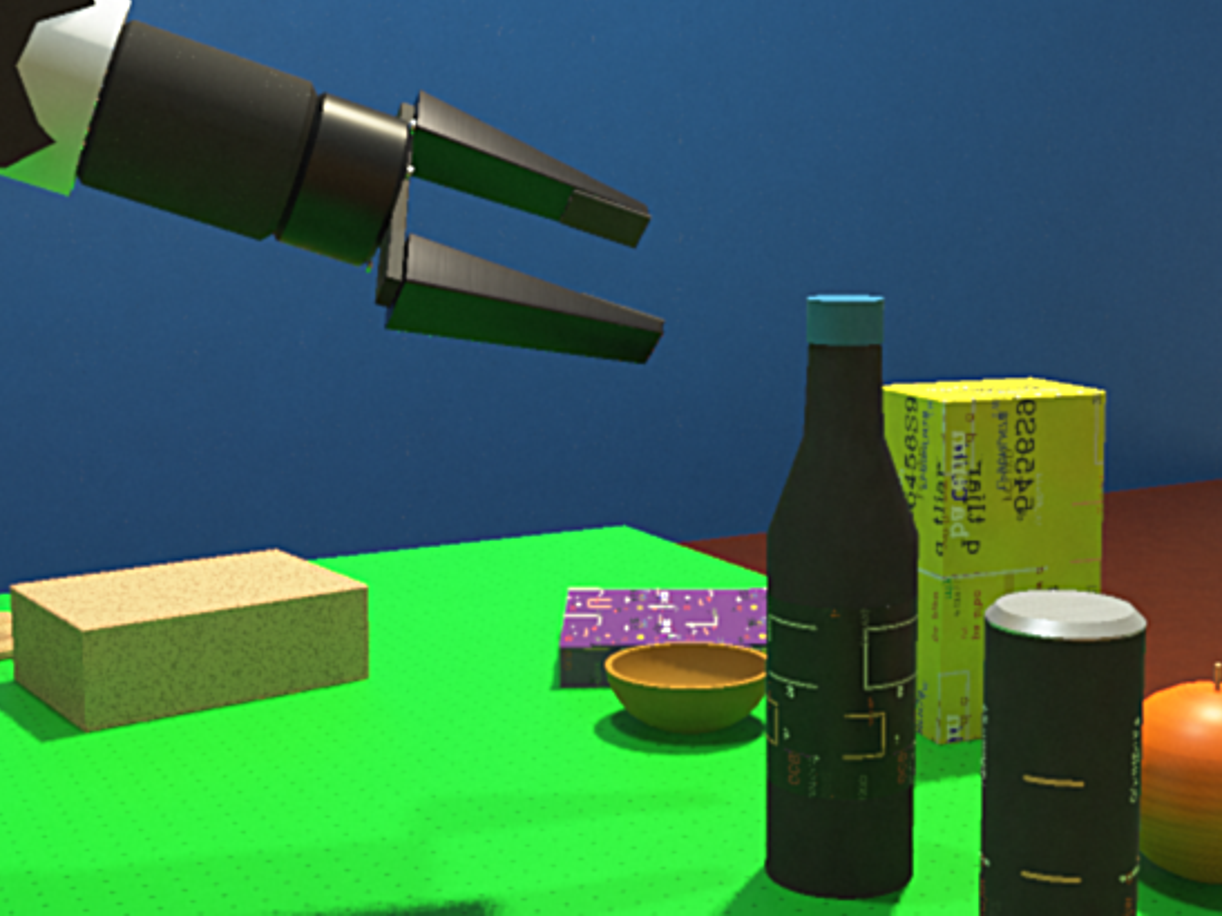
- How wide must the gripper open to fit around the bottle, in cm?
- 6 cm wide.
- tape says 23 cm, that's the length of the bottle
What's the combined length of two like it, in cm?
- That comes to 46 cm.
